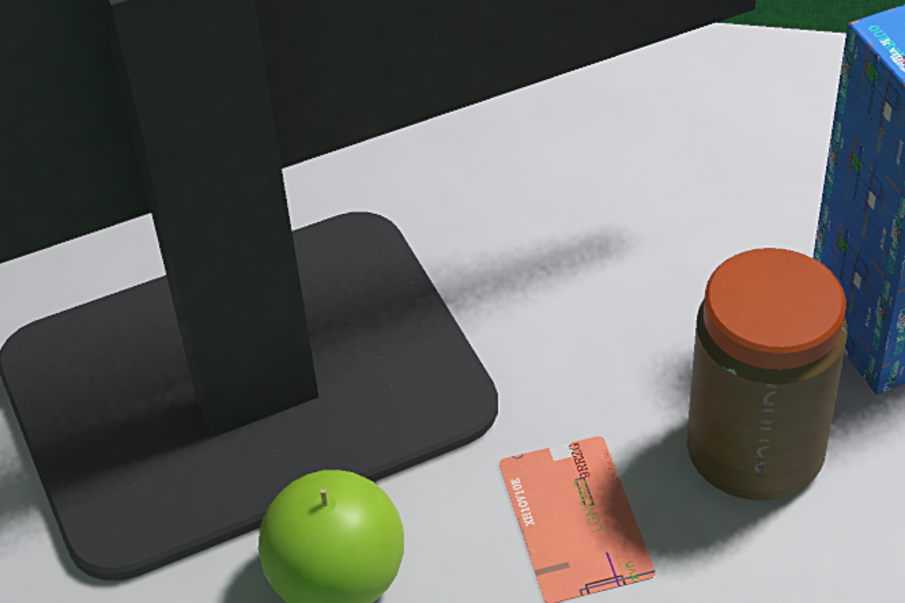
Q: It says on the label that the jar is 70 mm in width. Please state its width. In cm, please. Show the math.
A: Actual span = 7.0 cm (your figure)
Answer: 7.0 cm
